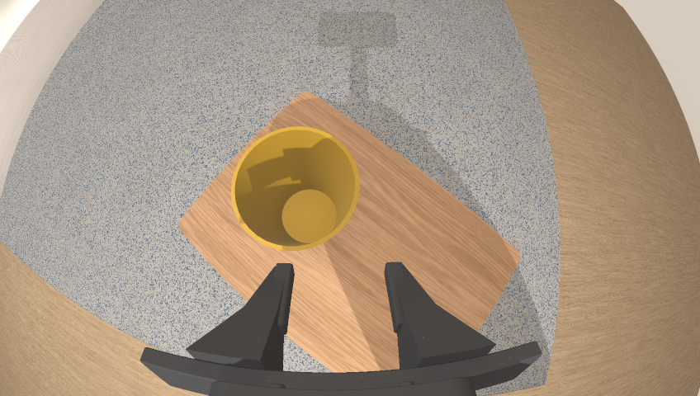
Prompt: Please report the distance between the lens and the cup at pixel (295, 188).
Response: 0.279 m

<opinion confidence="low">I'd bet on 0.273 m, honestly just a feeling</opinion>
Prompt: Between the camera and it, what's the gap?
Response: 0.279 m

